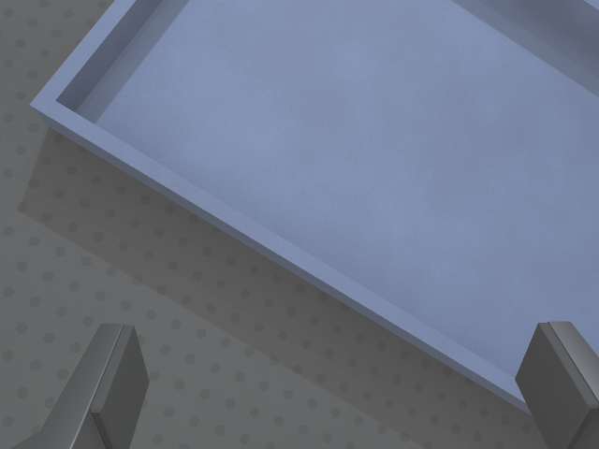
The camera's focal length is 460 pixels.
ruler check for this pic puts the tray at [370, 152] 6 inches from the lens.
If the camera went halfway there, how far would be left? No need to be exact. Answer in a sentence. That comes to 3 inches.
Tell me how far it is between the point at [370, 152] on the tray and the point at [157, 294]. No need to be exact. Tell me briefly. Straight line: 3 inches.
